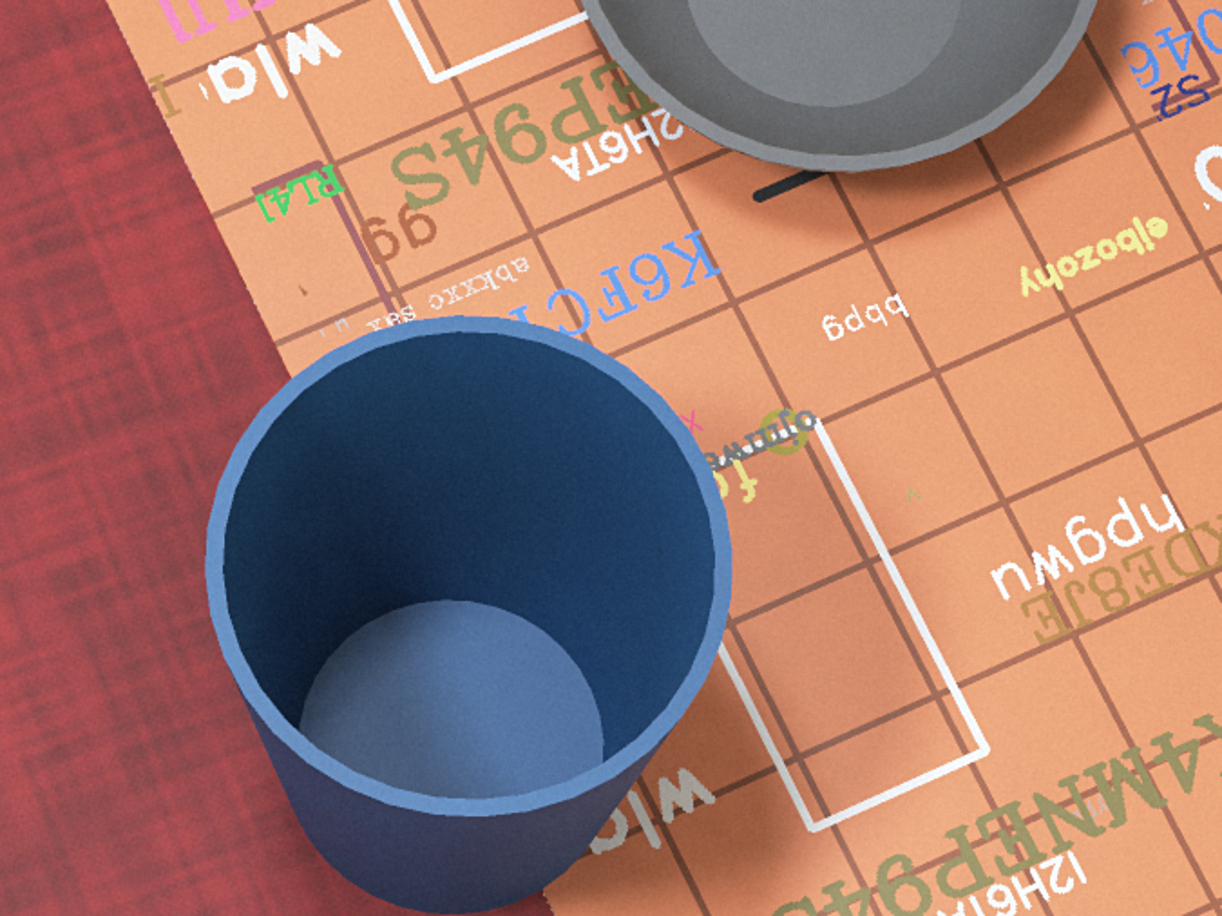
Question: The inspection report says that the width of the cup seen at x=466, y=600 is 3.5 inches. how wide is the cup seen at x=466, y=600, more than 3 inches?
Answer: yep

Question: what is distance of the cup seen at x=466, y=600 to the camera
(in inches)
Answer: approximately 47.1 inches

